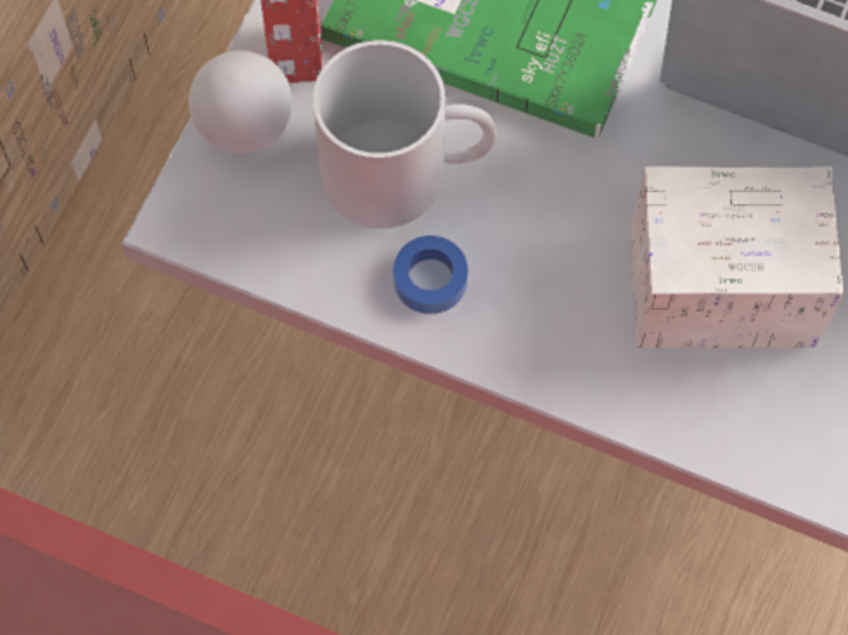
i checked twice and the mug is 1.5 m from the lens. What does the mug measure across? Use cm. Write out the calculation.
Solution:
Depth ≈ 150.0 cm (from the question)
Edges: (321, 71), (439, 189)
Apparent size = √((439 - 321)² + (189 - 71)²) = 167 px
Focal length ≈ 2000 px
Actual size = depth × apparent size / focal length = 150.0 × 167 / 2000 = 12.5 cm
